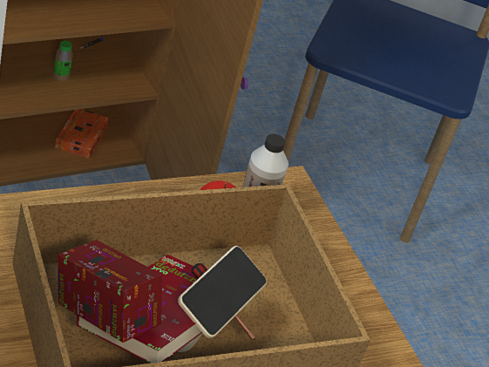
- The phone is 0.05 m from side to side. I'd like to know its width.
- 0.05 m.
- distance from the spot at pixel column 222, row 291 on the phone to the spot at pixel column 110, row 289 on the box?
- About 0.13 m.
